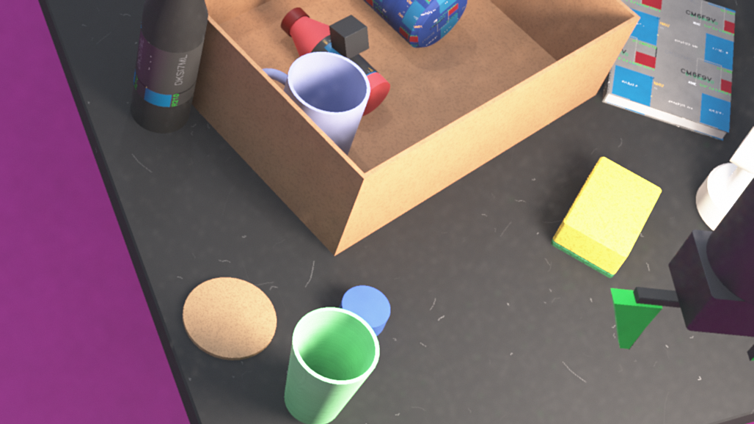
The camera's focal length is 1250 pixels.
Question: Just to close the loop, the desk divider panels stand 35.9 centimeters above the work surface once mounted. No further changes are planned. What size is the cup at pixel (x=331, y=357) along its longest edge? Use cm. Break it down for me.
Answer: Depth ≈ 106.6 cm
Edge pixels: (287, 407), (358, 317)
Apparent size = sqrt((358 - 287)^2 + (407 - 317)^2) = 115 px
True size = depth * apparent size / focal length = 106.6 * 115 / 1250 = 9.8 cm
